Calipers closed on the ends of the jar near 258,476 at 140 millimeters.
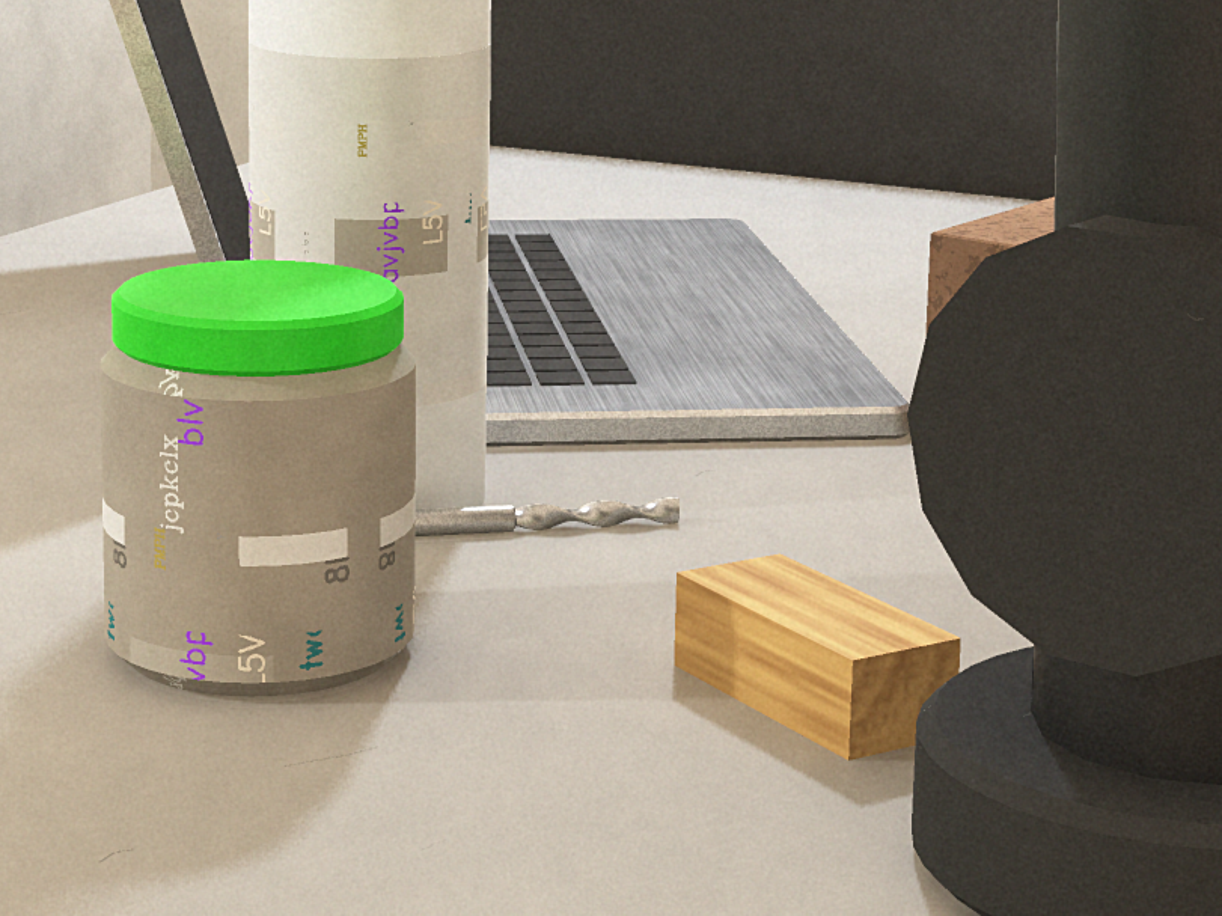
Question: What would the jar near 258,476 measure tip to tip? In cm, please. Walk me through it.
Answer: Actual size ≈ 14.0 cm (given)
Answer: 14.0 cm
